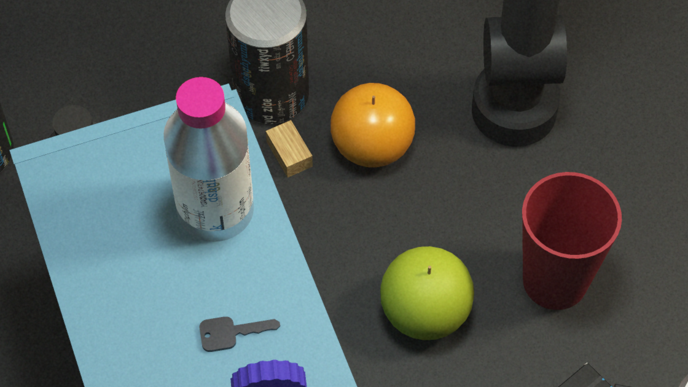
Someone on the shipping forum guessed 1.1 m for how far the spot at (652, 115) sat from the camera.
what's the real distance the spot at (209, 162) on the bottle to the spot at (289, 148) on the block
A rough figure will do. around 0.34 m
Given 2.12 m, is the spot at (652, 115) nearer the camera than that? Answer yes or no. yes
